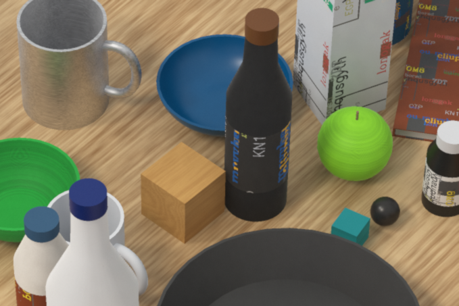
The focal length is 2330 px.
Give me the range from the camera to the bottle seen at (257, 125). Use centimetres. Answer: 209
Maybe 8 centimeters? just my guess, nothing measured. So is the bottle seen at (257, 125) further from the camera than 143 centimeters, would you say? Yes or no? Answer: Yes
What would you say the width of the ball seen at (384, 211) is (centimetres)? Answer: 3
